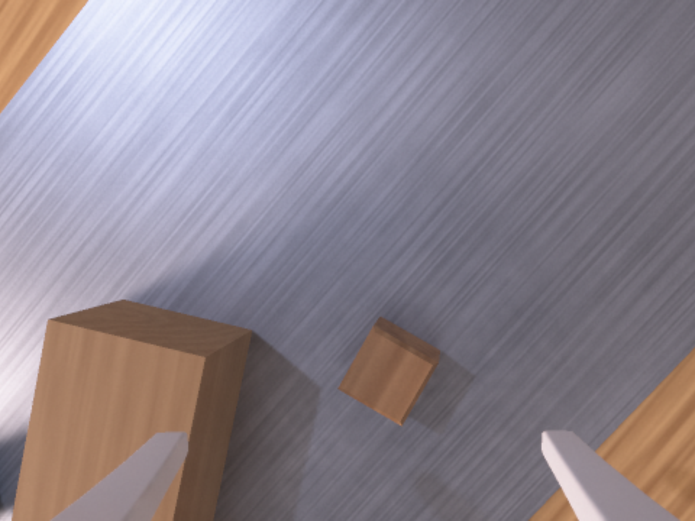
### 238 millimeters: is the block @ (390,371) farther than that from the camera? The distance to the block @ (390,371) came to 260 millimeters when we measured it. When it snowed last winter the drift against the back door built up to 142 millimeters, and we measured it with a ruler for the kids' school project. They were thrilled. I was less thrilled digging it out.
Yes

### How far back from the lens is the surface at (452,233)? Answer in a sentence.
The camera is 280 millimeters from the surface at (452,233).

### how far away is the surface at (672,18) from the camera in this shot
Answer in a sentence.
It's 263 millimeters away.

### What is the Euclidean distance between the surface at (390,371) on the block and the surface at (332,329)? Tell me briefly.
Straight line: 38 millimeters.

